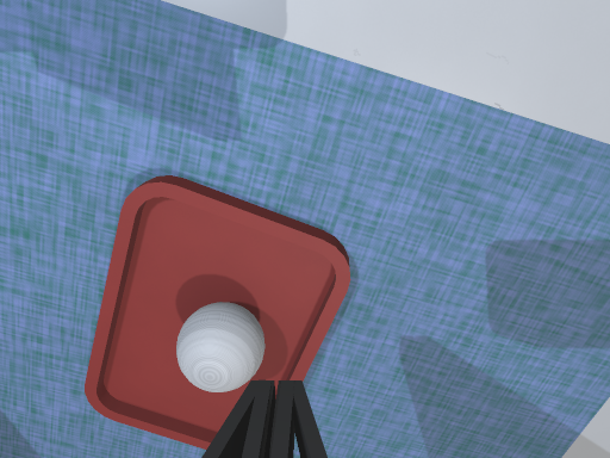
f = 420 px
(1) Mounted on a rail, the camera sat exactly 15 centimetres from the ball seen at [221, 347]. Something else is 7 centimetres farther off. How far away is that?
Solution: It works out to 22 centimetres.
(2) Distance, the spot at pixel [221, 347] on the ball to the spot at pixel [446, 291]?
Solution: Straight line: 9 centimetres.
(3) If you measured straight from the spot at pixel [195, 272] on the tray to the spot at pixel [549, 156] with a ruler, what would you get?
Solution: Straight line: 14 centimetres.
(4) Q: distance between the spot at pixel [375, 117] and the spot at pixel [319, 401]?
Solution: It comes to 14 centimetres.
